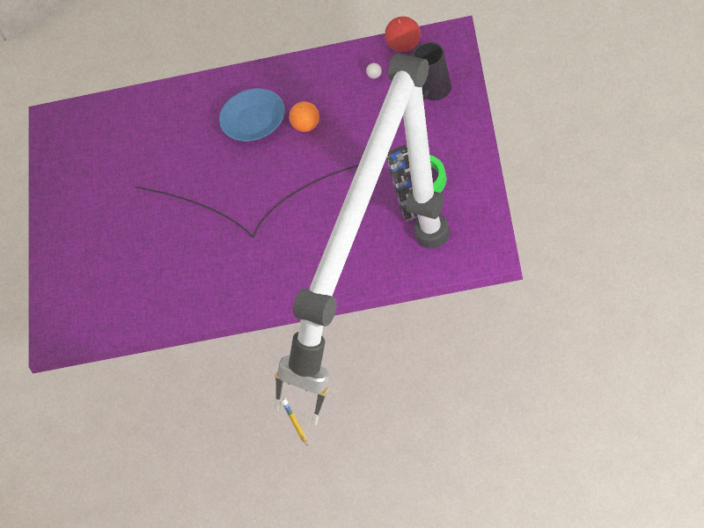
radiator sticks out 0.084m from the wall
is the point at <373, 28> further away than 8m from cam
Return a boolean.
False
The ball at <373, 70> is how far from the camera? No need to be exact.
3.9m.
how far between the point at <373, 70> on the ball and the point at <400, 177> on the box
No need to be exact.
0.4m.
